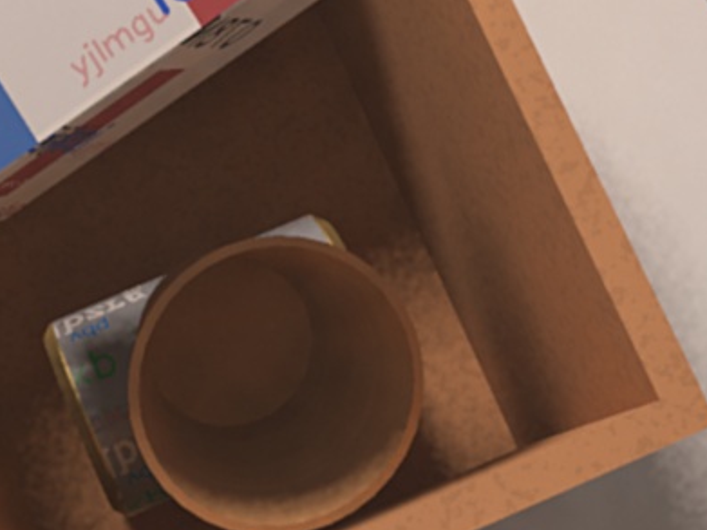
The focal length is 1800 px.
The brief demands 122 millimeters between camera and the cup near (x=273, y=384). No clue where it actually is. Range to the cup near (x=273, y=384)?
Depth: 615 millimeters.

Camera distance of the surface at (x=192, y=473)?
That's 557 millimeters.

